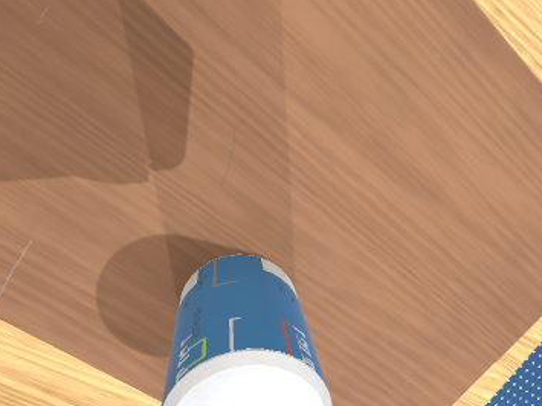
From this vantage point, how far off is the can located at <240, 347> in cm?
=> 18.4
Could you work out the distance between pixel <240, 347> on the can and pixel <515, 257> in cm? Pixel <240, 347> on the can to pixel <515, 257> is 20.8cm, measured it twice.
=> 20.8
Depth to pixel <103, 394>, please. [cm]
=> 28.6
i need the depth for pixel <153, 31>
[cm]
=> 23.3
